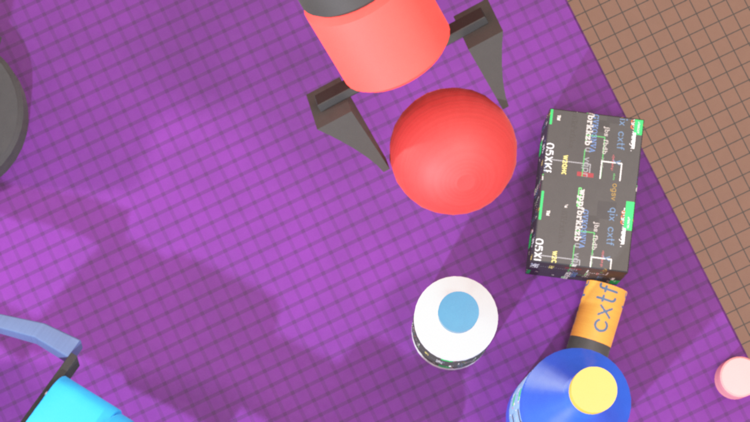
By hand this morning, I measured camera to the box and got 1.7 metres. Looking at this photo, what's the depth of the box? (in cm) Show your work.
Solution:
Depth = 170.0 cm (given)
Answer: 170.0 cm
